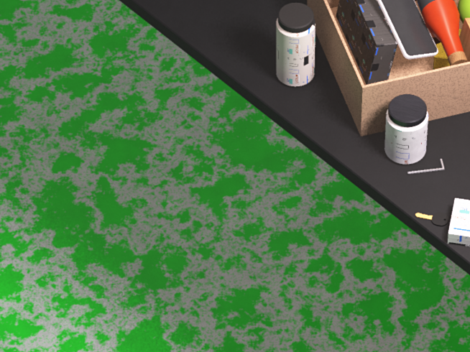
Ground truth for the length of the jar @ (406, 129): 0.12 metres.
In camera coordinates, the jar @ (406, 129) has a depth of 4.4 metres.
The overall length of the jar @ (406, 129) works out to 0.12 metres.
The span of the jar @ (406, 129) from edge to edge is 0.07 metres.
